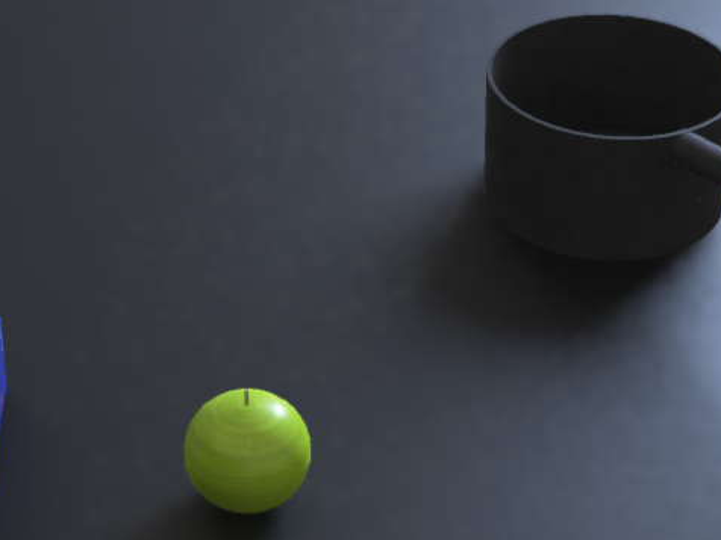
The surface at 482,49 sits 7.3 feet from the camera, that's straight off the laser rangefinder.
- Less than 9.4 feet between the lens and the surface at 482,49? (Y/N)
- Y
